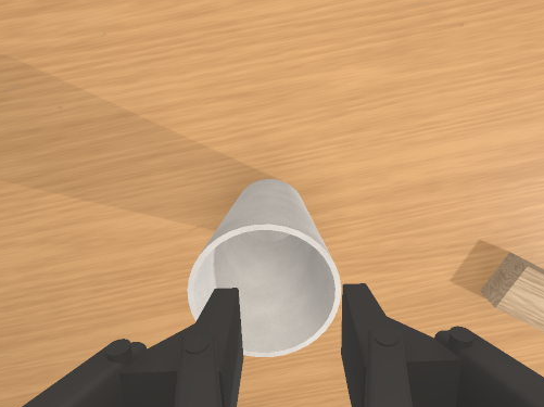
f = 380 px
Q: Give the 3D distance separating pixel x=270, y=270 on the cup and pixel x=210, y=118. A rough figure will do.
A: 12 centimeters
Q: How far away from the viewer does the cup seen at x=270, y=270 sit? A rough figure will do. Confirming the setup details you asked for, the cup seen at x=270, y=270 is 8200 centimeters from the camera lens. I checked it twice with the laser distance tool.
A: That 8200 centimeters doesn't fit this picture. I'd estimate 27 centimeters.
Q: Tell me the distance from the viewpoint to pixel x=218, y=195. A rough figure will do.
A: 30 centimeters
